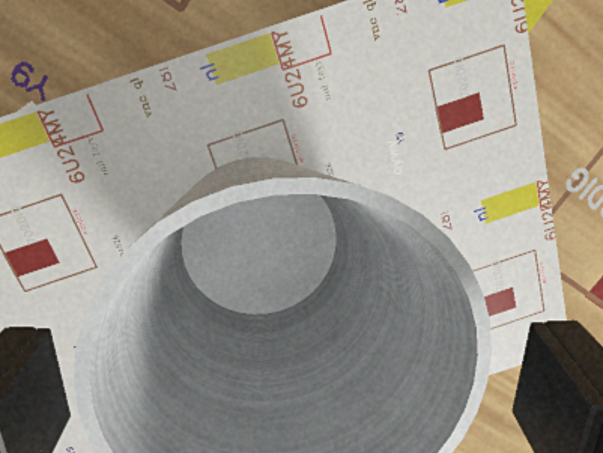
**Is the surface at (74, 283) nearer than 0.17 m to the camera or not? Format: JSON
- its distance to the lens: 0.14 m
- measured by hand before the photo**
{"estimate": true}

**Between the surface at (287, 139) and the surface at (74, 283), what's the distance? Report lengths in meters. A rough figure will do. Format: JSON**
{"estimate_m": 0.07}

